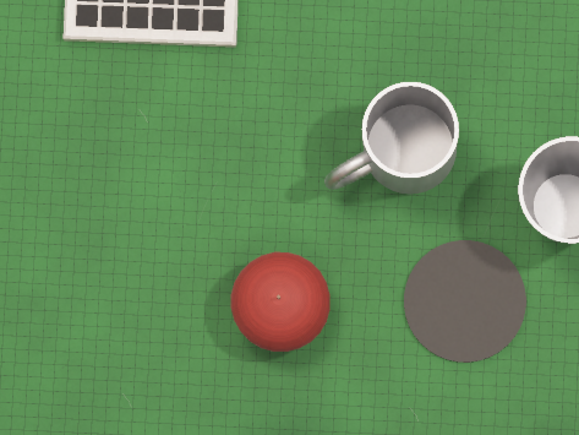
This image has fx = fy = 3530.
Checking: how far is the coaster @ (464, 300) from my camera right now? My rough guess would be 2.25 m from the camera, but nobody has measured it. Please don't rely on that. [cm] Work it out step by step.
Actual size ≈ 9.1 cm
Opposite edges: (404, 301), (525, 301)
Size in the image = 525 − 404 = 121 px
Depth = focal length × actual size / size in the image = 3530 × 9.1 / 121 = 265.5 cm
